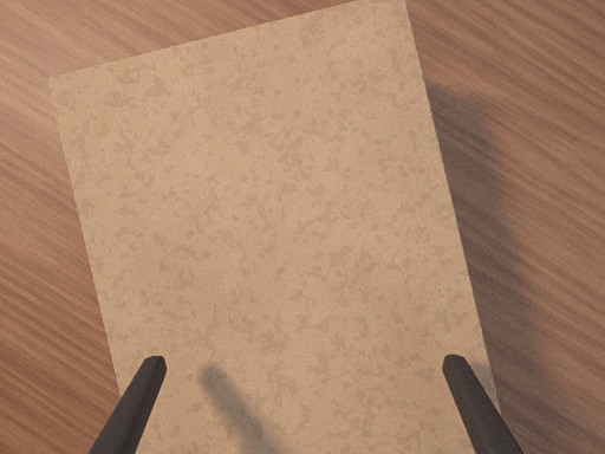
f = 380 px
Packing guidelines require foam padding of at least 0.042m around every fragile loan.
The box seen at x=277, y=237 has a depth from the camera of 0.15m.
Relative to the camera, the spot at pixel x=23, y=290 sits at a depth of 0.22m.
